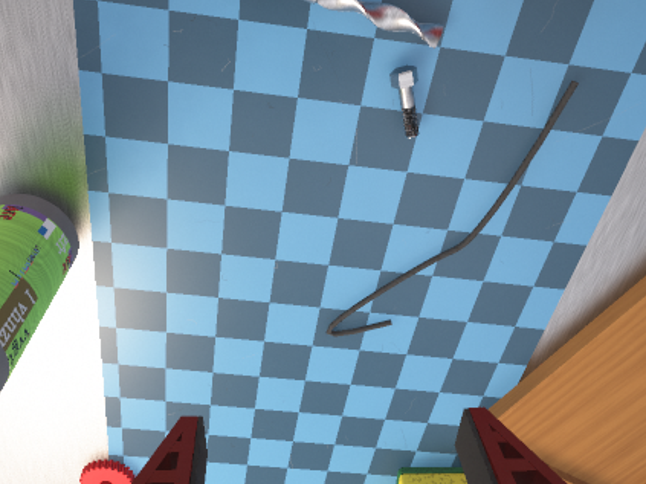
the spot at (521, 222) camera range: 368 millimeters
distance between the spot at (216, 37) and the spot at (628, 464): 481 millimeters
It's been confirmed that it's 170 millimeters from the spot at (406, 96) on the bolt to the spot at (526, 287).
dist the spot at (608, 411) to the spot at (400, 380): 177 millimeters
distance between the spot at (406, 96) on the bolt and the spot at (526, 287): 170 millimeters
